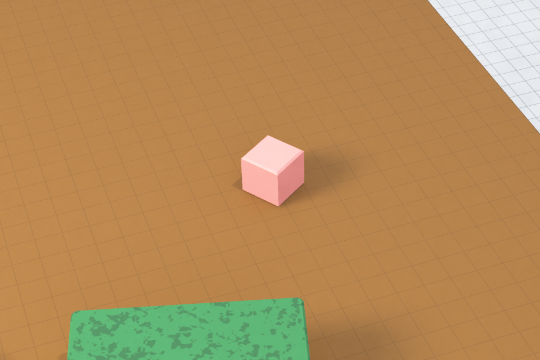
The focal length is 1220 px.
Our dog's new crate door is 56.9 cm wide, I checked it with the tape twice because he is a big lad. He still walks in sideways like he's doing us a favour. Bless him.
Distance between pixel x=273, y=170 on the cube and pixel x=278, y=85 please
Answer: In the real scene, pixel x=273, y=170 on the cube and pixel x=278, y=85 are separated by 10.9 cm, point to point.
